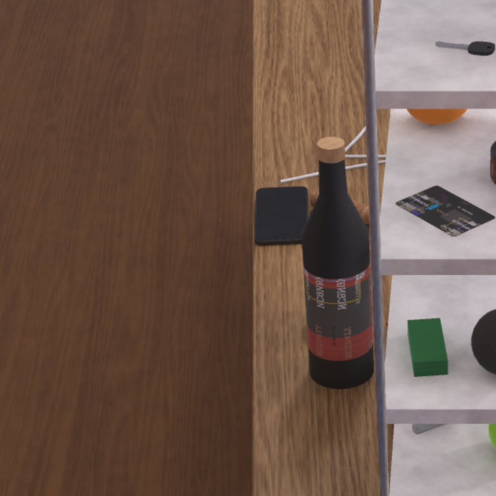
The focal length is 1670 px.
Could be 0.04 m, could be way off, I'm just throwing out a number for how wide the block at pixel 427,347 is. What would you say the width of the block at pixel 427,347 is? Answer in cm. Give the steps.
Distance from the camera ≈ 165.4 cm
Edge pixels: (409, 349), (445, 344)
Apparent size = √((445 − 409)² + (349 − 344)²) = 36 px
Real size = distance from the camera × apparent size ÷ focal length = 165.4 × 36 ÷ 1670 = 3.6 cm
